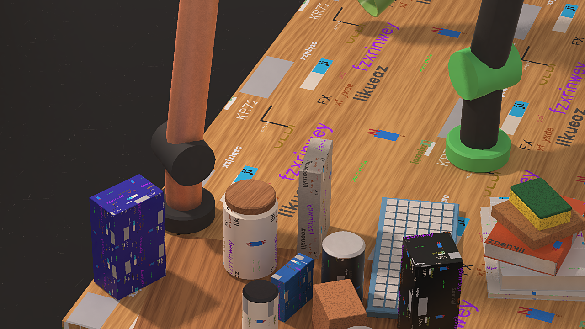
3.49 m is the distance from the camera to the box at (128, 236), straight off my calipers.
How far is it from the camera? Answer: 3.49 m.
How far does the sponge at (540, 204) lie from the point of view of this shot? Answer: Depth: 3.59 m.
